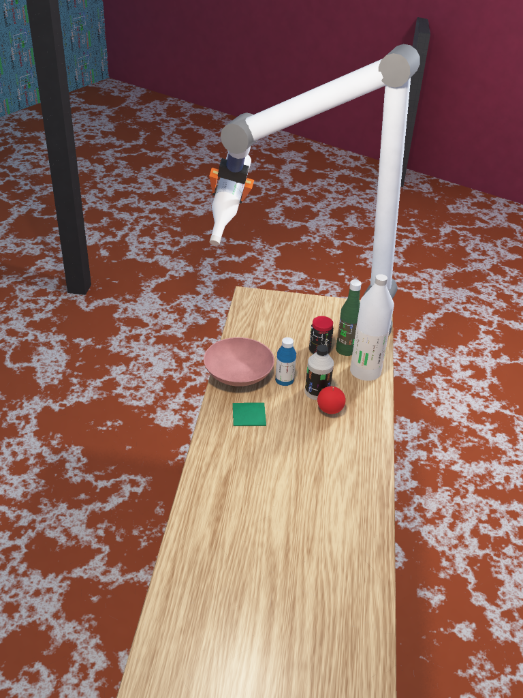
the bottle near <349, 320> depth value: 207cm
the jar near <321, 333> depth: 208cm
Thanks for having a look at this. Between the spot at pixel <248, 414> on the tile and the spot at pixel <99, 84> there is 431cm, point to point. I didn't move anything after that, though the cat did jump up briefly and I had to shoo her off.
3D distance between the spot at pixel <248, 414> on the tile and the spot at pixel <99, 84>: 431cm
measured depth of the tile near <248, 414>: 193cm
